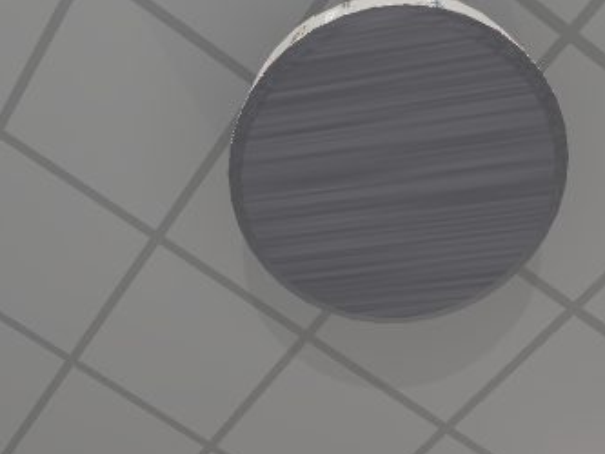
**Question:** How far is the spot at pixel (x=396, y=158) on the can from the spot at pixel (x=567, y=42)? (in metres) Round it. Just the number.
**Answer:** 0.06

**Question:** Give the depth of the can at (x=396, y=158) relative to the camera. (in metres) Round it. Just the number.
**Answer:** 0.21

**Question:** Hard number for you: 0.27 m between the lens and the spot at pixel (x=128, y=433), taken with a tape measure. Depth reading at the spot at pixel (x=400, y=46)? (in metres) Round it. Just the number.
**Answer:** 0.18

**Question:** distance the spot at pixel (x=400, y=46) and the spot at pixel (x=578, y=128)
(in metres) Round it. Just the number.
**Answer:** 0.07

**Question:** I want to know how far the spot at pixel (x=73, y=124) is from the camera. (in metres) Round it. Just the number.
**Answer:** 0.23

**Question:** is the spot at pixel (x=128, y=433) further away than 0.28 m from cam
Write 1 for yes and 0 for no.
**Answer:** 0

